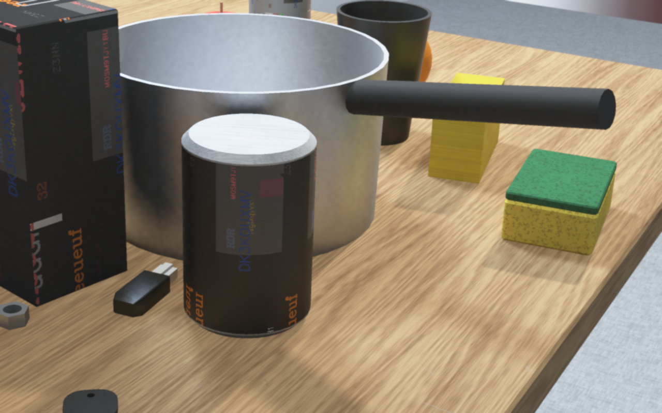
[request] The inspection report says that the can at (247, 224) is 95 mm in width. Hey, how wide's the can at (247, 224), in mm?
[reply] 95 mm
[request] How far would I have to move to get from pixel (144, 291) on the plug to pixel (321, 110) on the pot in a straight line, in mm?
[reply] 202 mm
